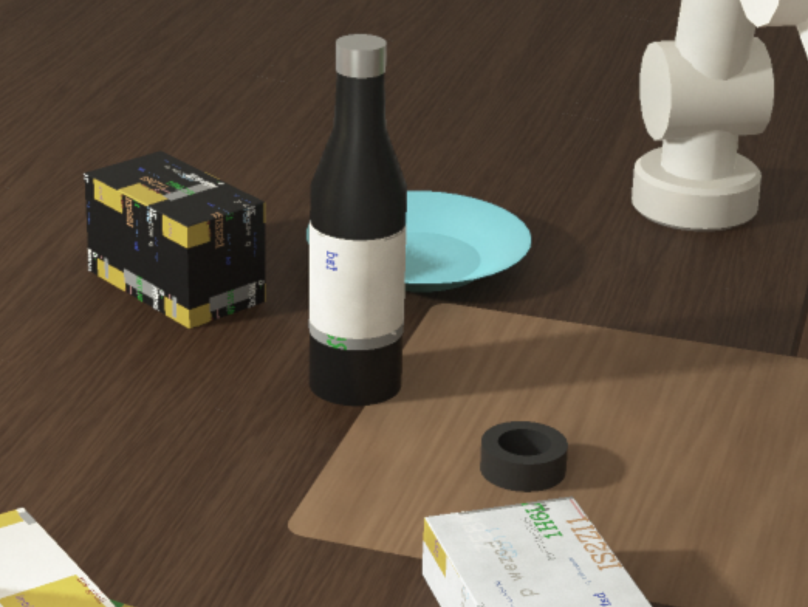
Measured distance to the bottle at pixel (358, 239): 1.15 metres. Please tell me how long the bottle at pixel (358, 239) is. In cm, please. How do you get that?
Depth ~ 115.0 cm (your figure)
Edges: (358, 34), (358, 404)
Size in the image = 404 - 34 = 370 px
Focal length ~ 2070 px
True size = depth * size in the image / focal length = 115.0 * 370 / 2070 = 20.6 cm
